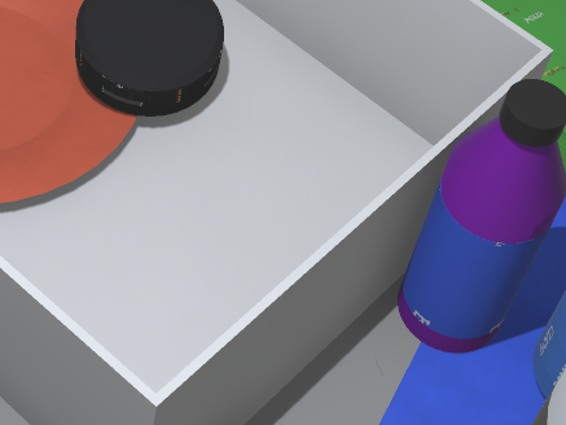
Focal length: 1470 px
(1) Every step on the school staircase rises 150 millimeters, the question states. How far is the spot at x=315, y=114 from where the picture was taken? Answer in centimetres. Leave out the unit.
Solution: 88
